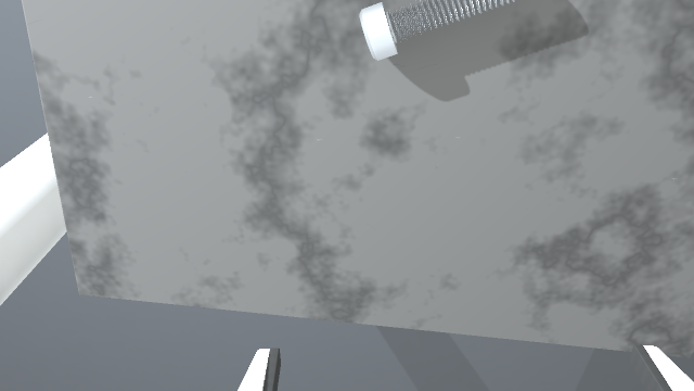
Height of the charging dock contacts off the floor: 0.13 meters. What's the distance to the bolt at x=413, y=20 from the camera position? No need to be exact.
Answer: Looks like 0.3 meters.
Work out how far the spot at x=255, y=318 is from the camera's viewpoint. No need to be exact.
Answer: Close to 1.59 meters.
